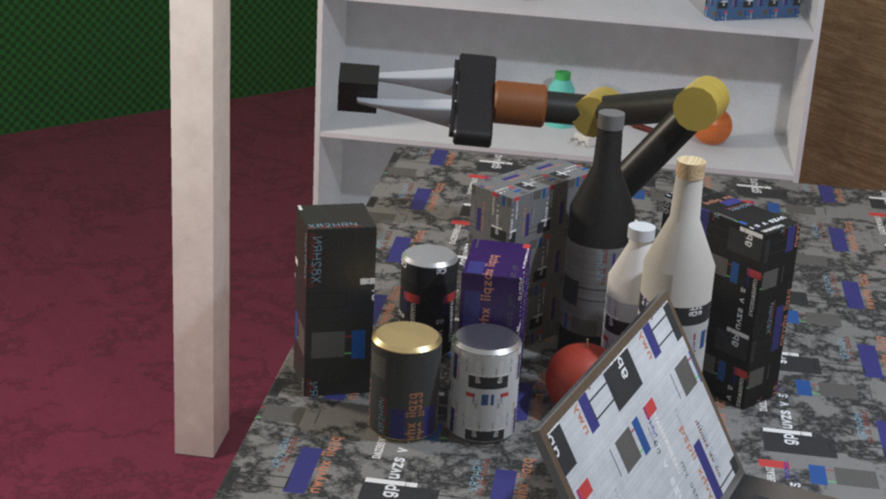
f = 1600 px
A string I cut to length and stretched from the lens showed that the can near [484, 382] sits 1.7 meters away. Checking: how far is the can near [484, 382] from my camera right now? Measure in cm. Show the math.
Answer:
Depth = 170.0 cm (given)
There's nothing to calculate: the depth is 170.0 cm.
